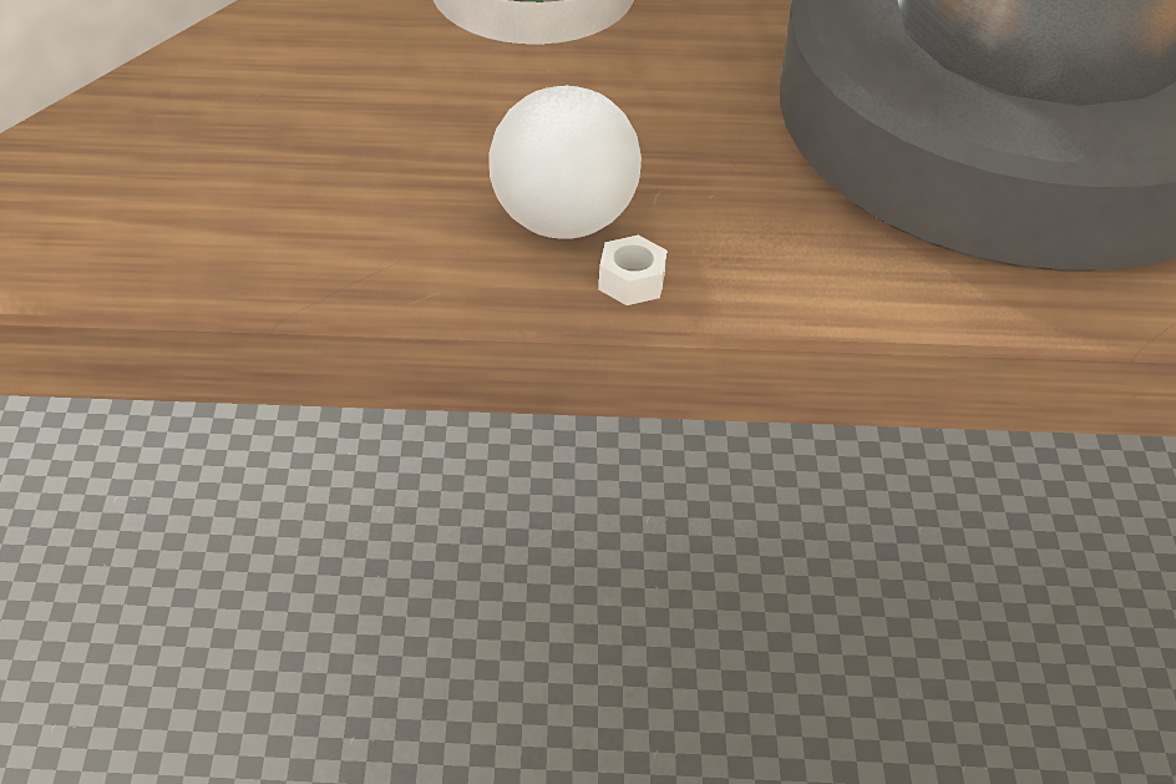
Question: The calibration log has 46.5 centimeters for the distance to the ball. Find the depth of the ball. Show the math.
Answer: Distance from the camera ≈ 46.5 cm (given)
There's nothing to calculate: the depth is 46.5 cm.
